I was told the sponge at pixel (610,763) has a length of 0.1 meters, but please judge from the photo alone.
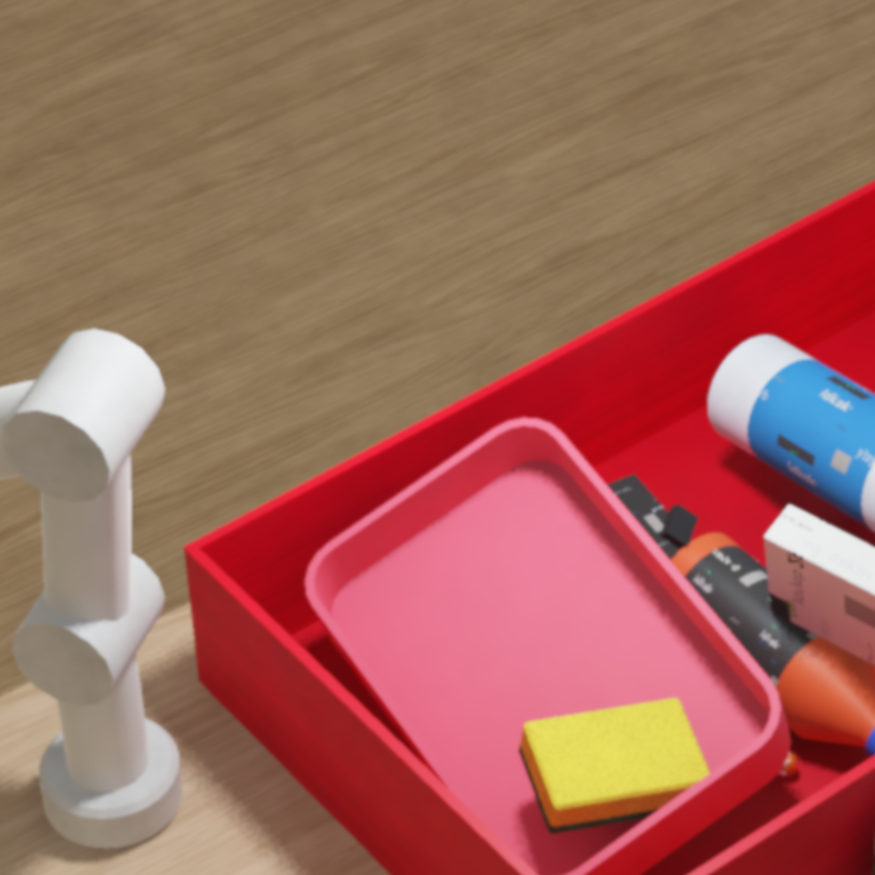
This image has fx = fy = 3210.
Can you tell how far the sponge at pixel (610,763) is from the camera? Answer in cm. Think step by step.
Actual size ~ 10.3 cm
Edges: (531, 779), (700, 751)
Size in the image = sqrt((700 - 531)**2 + (779 - 751)**2) = 171 px
Distance from the camera = focal length * actual size / size in the image = 3210 * 10.3 / 171 = 193.4 cm
